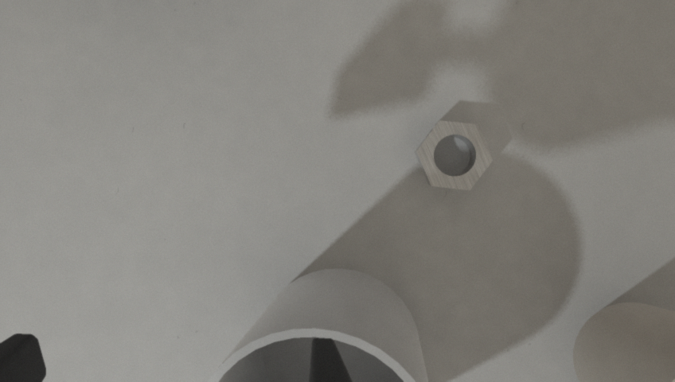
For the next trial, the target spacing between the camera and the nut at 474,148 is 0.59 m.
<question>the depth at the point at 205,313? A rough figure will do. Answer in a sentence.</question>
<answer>The camera sees the point at 205,313 at a depth of 0.27 m.</answer>
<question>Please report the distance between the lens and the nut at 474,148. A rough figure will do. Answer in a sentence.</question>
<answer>The z-distance from the camera to the nut at 474,148 is 0.24 m.</answer>
